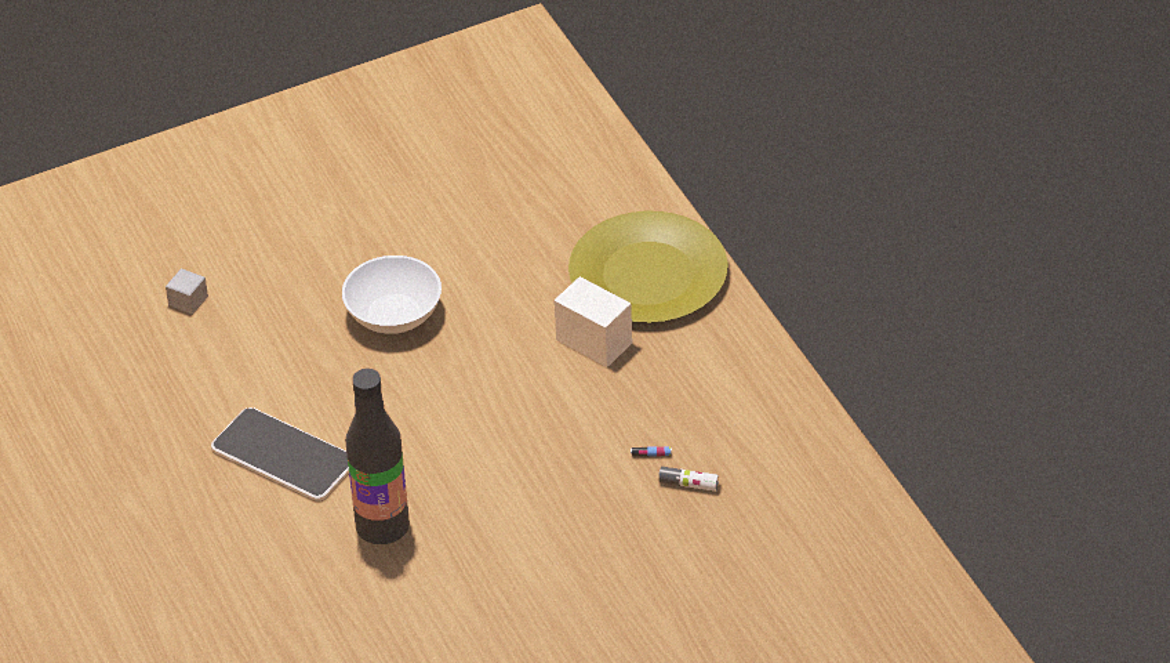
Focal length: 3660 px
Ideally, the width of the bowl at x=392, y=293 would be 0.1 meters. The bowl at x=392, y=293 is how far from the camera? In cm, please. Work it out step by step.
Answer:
Physical span: about 11.2 cm
Edge pixels: (342, 294), (439, 294)
Apparent span = 439 - 342 = 97 px
Depth = focal length * physical span / apparent span = 3660 * 11.2 / 97 = 422.6 cm
